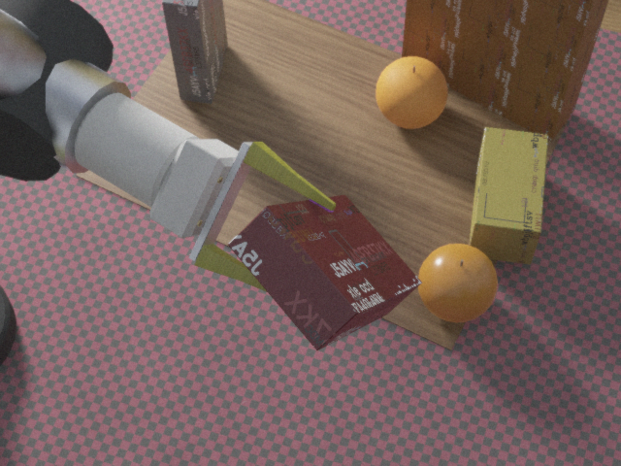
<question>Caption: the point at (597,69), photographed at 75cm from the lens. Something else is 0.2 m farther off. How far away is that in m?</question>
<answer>0.95</answer>
